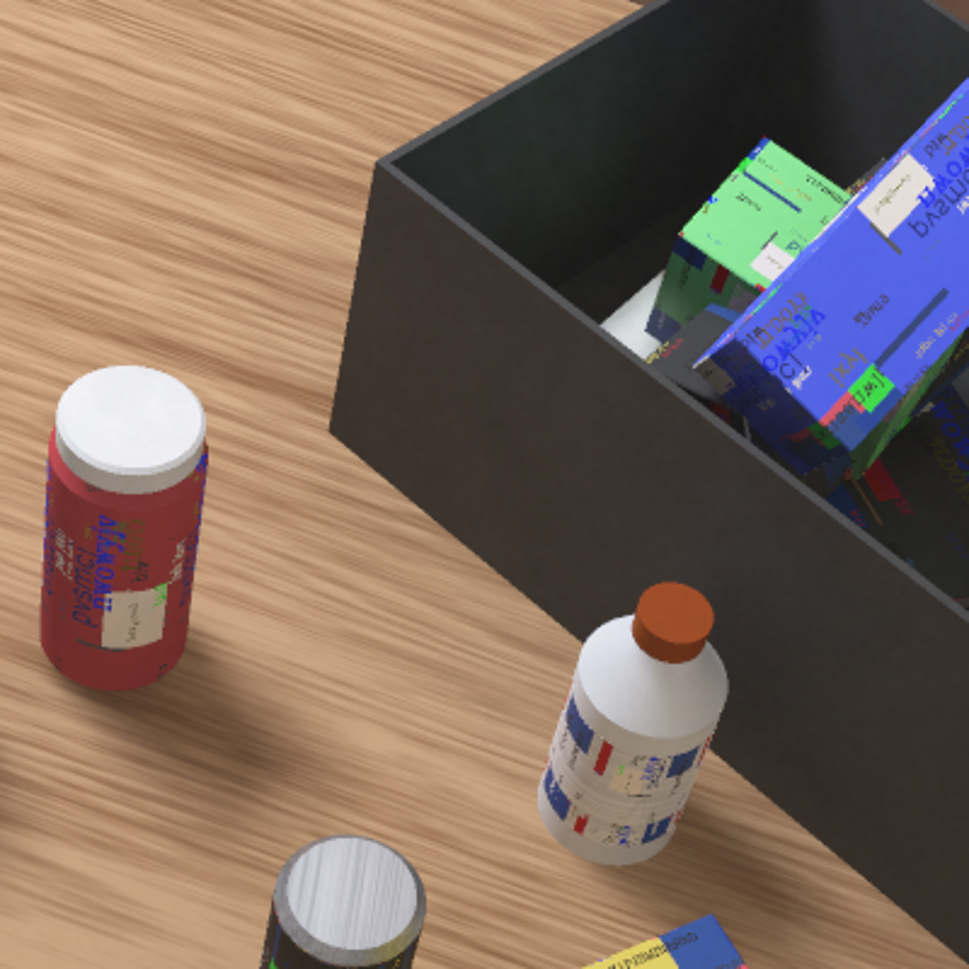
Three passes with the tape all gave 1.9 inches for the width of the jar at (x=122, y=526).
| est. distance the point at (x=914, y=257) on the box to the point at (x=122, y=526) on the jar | 10.8 inches |
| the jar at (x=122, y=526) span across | 1.9 inches |
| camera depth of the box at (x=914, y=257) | 33.2 inches |
